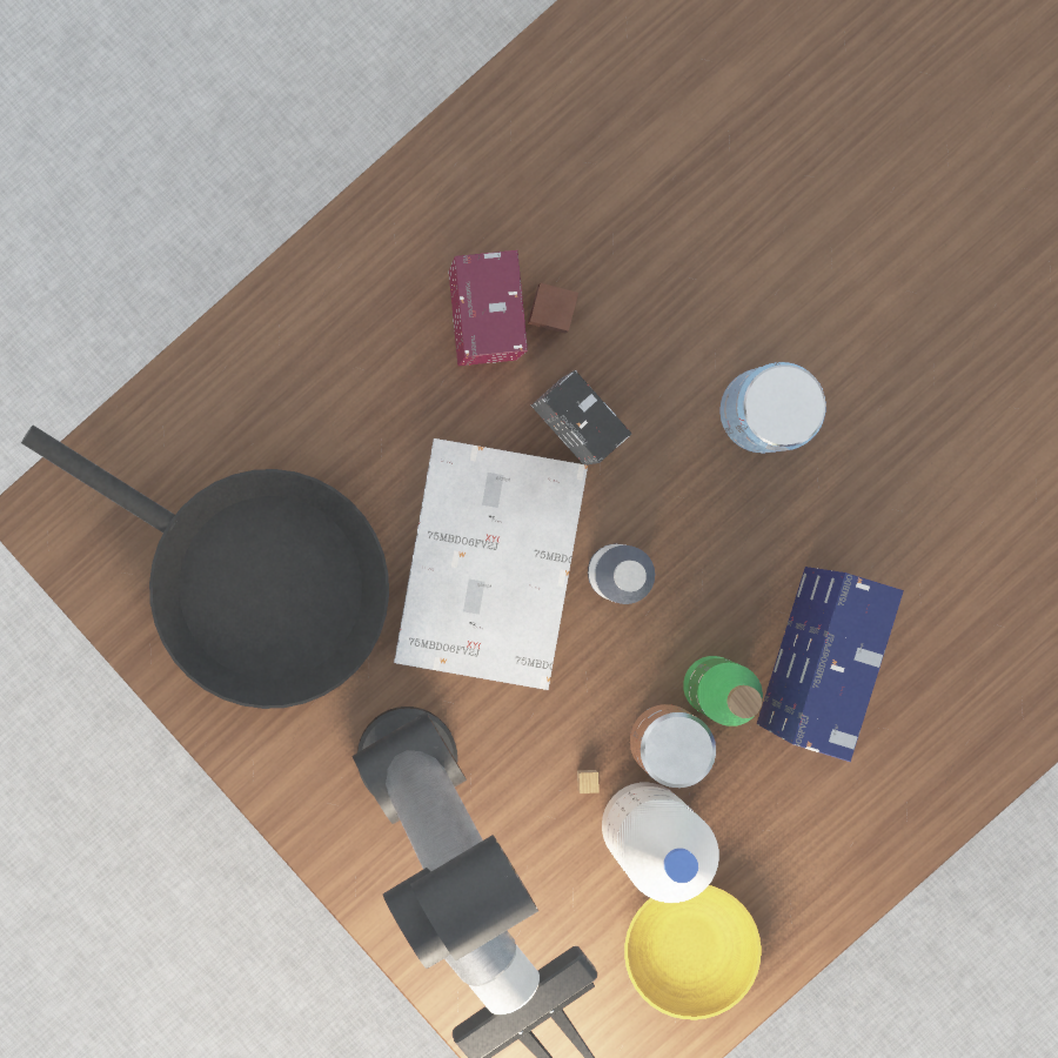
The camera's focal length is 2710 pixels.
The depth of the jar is 2.6m.
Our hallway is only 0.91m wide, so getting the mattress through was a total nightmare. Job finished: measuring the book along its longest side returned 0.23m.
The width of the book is 0.16m.
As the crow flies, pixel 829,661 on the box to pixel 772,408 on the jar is 0.26m.
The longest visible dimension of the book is 0.23m.
